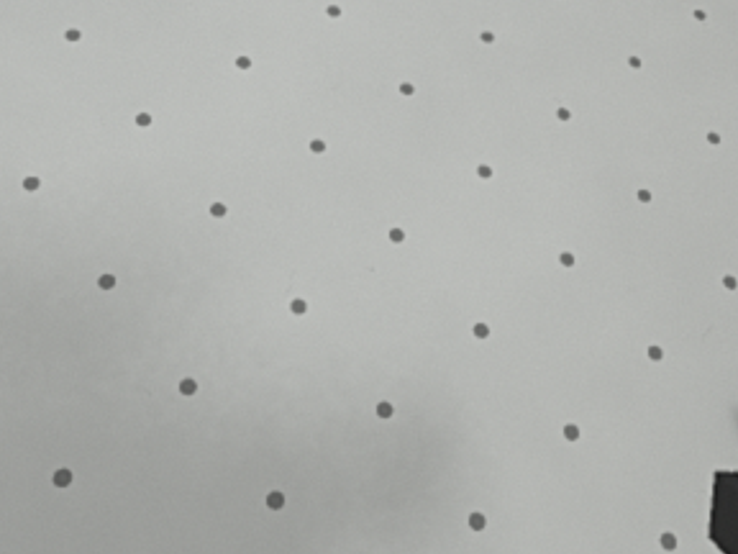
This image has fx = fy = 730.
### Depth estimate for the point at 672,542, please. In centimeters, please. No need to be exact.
Estimated at 19 centimetres.

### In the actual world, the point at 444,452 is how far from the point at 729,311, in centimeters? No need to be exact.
Somewhere around 10 centimetres.

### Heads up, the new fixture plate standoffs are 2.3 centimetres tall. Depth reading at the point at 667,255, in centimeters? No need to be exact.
22 centimetres, roughly.

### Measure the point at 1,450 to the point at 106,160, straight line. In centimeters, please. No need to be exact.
Close to 8 centimetres.

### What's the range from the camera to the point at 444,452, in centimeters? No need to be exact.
19 centimetres, roughly.

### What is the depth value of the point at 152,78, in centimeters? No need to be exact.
Somewhere near 22 centimetres.

